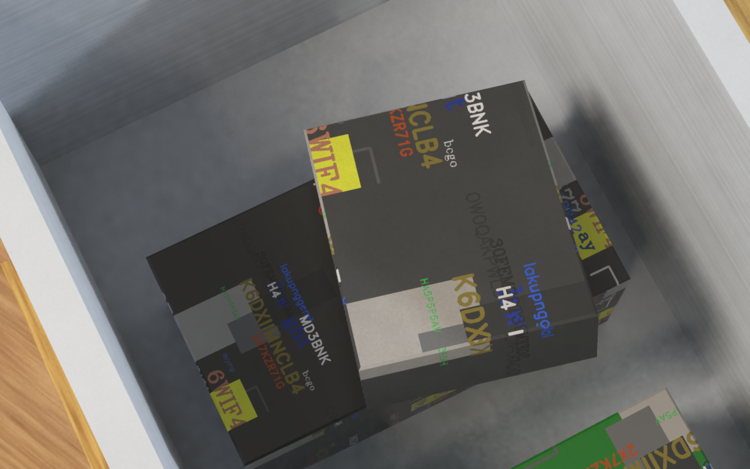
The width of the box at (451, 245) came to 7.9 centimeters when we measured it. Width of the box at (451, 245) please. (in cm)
7.9
